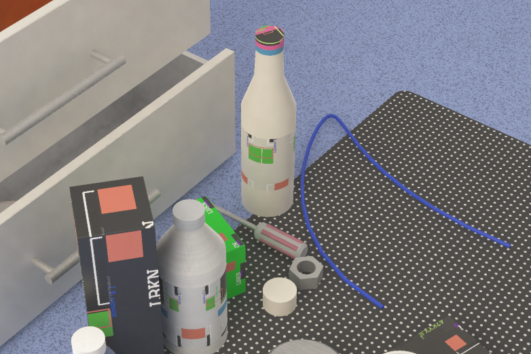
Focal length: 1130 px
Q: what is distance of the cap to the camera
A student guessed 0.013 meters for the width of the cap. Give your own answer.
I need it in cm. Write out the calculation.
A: Real size ≈ 3.4 cm
Edge pixels: (263, 296), (296, 296)
Size in pixels = 296 − 263 = 33 px
Distance = focal length × real size / size in pixels = 1130 × 3.4 / 33 = 116.4 cm
